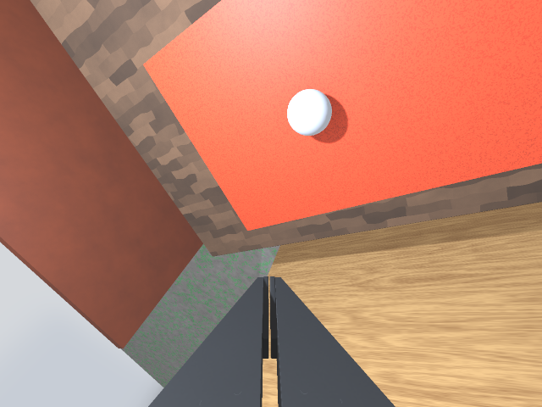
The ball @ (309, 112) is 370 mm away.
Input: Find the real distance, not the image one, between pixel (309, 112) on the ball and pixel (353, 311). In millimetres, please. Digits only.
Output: 535
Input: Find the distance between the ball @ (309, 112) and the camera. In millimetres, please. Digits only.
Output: 370
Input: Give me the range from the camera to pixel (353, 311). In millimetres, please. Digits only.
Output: 680
